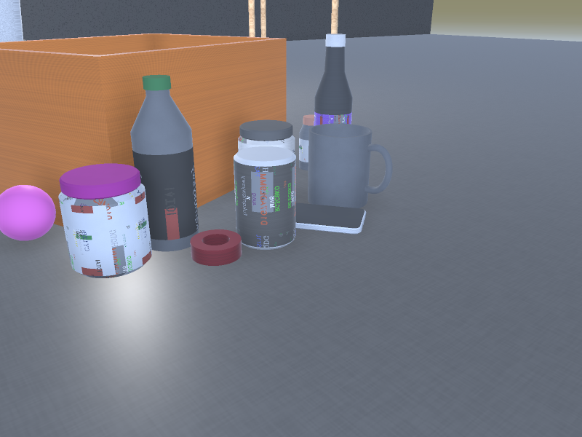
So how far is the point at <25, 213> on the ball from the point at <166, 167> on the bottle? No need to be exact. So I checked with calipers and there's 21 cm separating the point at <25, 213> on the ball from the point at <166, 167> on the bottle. 21 cm.
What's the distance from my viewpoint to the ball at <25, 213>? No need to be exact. 70 cm.
